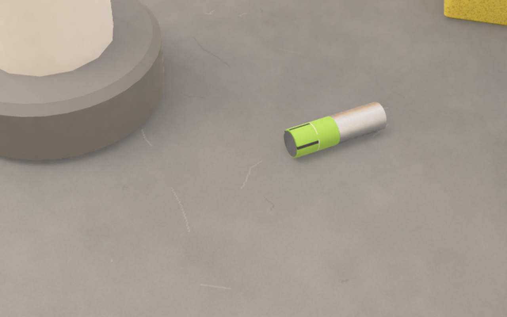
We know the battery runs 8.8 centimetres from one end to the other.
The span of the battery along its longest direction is 8.8 centimetres.
